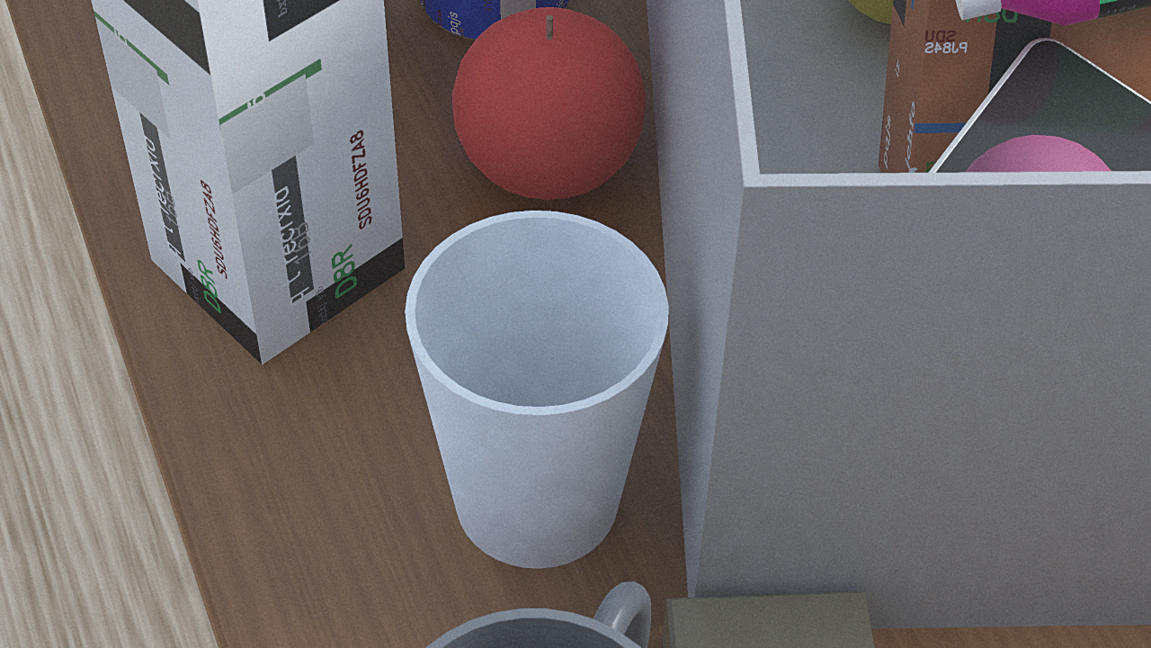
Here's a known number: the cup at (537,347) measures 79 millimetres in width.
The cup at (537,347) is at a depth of 706 millimetres.
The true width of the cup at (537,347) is 79 millimetres.
